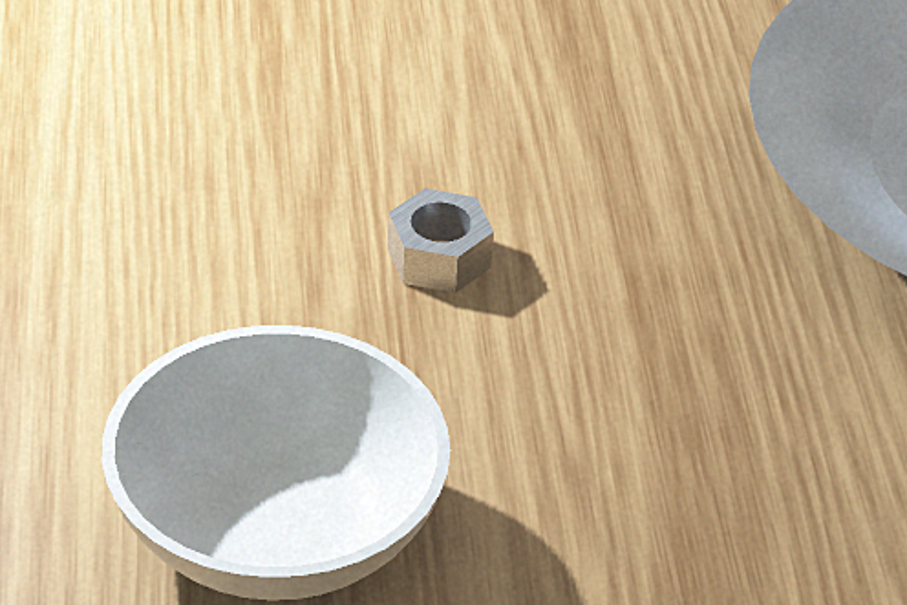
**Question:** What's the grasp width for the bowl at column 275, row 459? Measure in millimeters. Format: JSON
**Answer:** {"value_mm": 81}

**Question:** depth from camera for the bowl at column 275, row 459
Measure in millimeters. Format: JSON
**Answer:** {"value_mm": 575}

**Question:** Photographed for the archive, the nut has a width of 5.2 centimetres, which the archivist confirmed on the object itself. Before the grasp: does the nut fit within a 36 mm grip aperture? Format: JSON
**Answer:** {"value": false}

